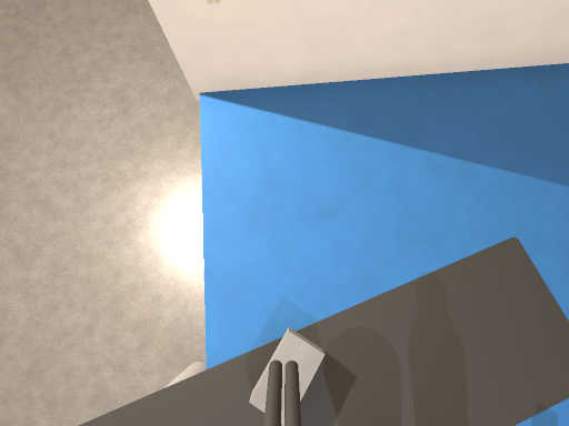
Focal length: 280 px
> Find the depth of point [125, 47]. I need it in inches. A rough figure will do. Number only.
56
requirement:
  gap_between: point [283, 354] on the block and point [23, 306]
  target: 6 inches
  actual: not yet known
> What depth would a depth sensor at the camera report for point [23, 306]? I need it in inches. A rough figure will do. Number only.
44
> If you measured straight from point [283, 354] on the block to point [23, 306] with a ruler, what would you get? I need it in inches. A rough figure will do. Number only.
53
